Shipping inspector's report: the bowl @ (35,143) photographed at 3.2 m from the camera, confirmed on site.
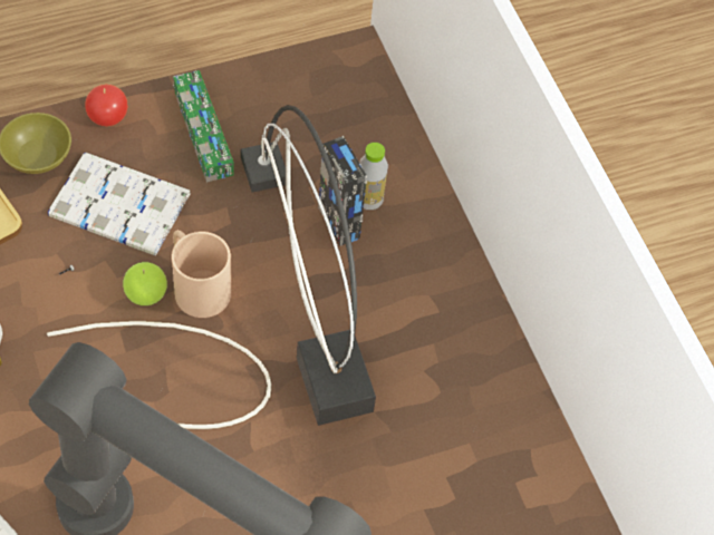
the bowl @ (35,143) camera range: 3.2 m
